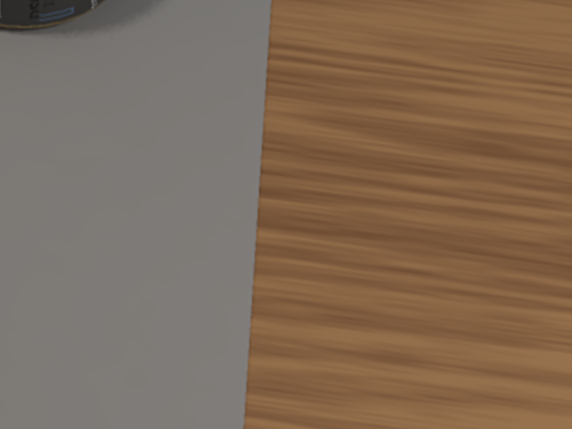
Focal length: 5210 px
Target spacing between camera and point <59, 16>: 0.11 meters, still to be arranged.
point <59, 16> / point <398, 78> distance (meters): 0.14
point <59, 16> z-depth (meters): 2.06
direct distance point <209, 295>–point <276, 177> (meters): 0.07
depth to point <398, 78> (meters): 2.05
